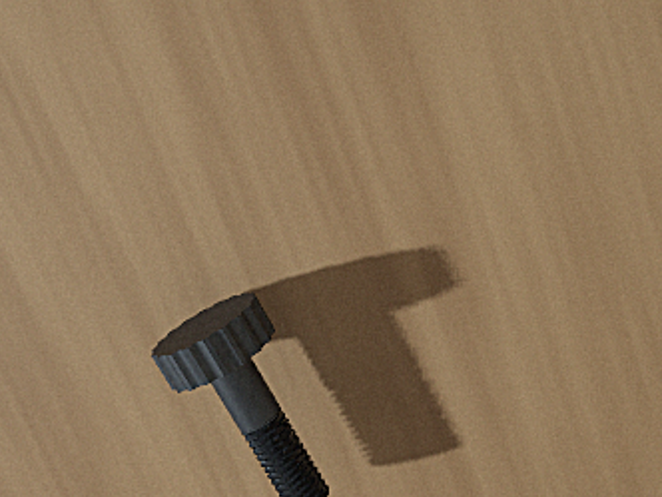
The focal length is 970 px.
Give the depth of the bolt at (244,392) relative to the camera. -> Somewhere near 7.7 inches.
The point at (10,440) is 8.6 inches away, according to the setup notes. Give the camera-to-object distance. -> 8.6 inches.
